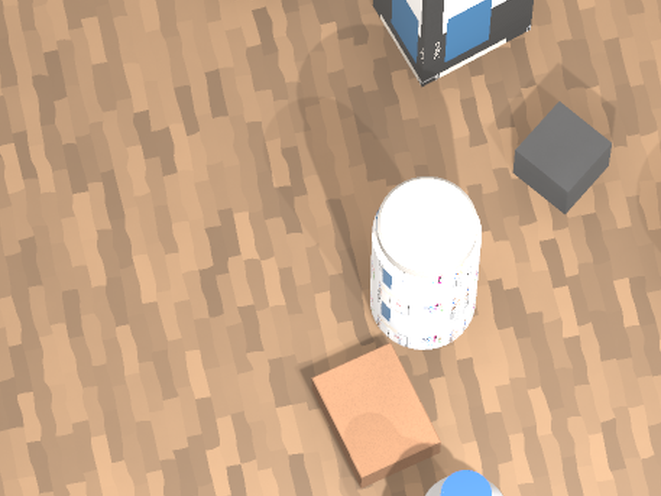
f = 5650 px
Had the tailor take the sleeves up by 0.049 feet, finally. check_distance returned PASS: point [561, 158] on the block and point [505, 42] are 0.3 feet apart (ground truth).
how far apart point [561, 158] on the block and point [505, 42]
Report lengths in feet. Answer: 0.3
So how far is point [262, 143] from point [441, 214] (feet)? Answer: 0.6
